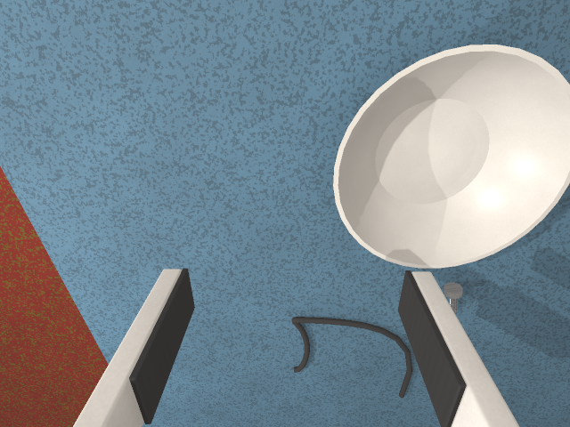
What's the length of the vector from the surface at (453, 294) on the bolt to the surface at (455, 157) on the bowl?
Roughly 0.119 metres in a straight line.

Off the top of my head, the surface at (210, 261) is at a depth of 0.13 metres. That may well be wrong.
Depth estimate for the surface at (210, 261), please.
About 0.287 metres.

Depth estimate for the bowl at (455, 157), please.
Somewhere near 0.23 metres.

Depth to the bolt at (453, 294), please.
It's 0.278 metres away.

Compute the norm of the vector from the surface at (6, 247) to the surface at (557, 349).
Straight line: 1.421 metres.

